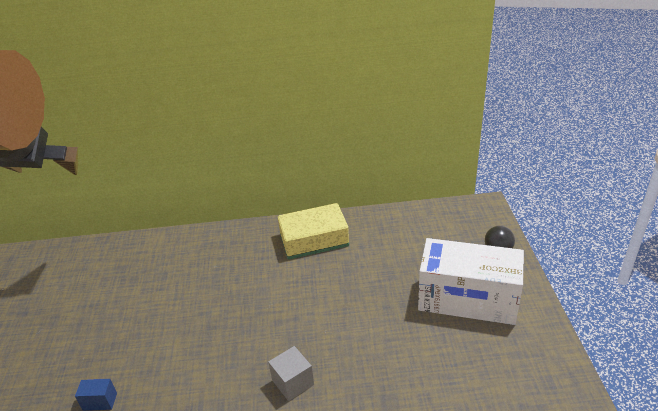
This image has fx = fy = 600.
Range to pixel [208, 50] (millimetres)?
971
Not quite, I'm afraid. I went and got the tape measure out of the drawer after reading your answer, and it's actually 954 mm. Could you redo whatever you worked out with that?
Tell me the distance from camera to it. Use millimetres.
954
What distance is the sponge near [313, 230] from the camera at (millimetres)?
871
